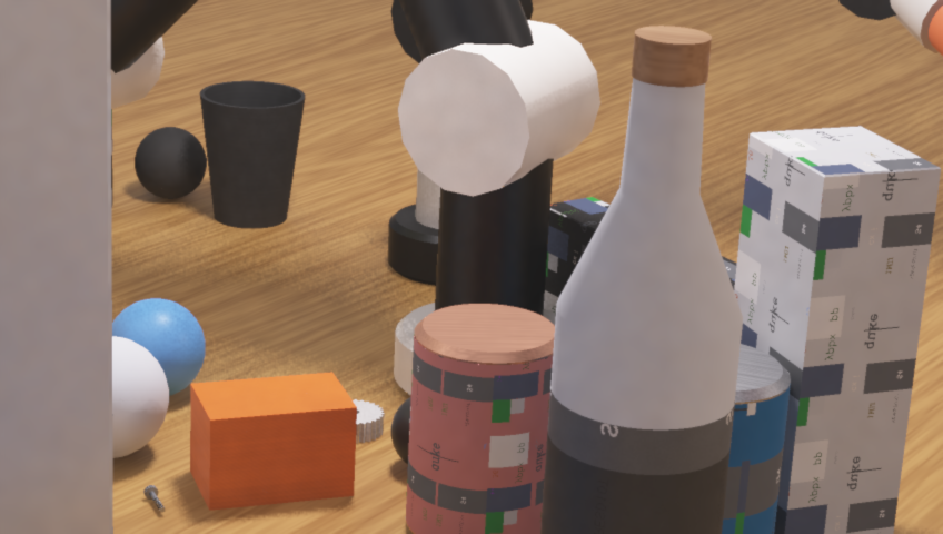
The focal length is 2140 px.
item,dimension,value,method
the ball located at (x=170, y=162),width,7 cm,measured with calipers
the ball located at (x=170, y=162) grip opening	7 cm
